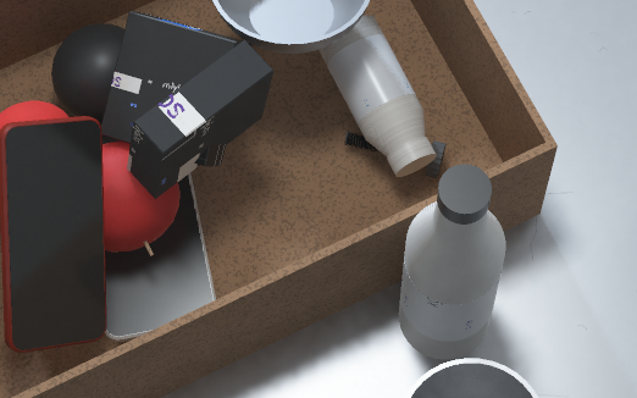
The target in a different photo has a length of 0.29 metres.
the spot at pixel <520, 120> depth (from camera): 1.42 metres
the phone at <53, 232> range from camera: 1.4 metres
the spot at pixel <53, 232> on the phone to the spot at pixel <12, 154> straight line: 0.06 metres
